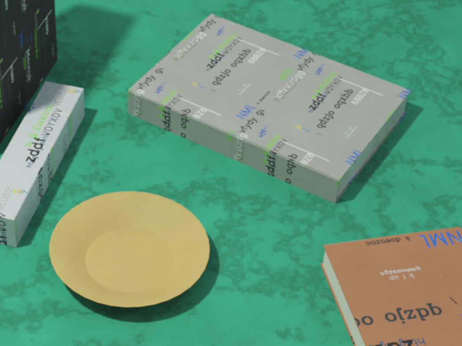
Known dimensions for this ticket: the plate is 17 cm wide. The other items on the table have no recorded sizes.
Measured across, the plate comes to 17 cm.
